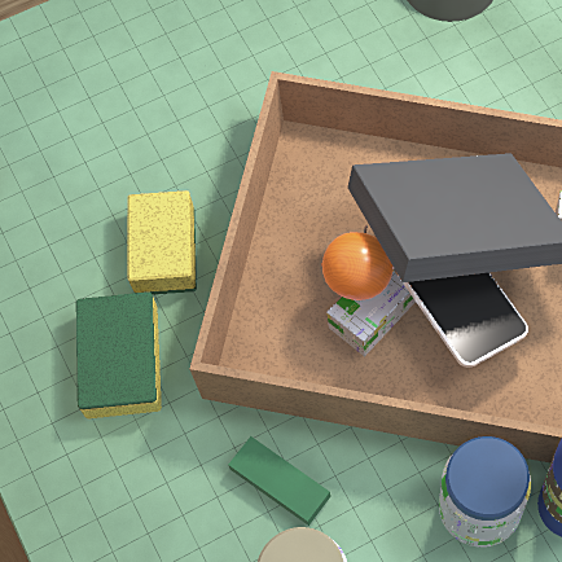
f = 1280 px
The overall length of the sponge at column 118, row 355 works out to 0.108 meters.
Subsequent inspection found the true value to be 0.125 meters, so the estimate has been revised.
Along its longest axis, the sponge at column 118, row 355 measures 0.125 meters.
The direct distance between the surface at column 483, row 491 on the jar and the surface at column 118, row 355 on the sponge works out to 0.405 meters.
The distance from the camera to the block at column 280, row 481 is 1.266 meters.
